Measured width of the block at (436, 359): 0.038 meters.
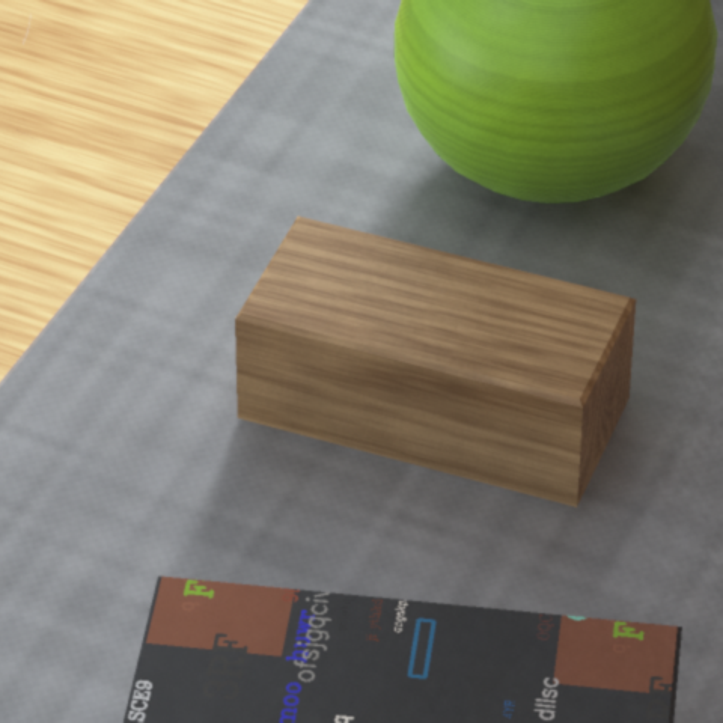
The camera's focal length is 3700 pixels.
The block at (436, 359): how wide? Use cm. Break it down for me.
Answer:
Real size = 3.8 cm (given)
So the width is 3.8 cm.
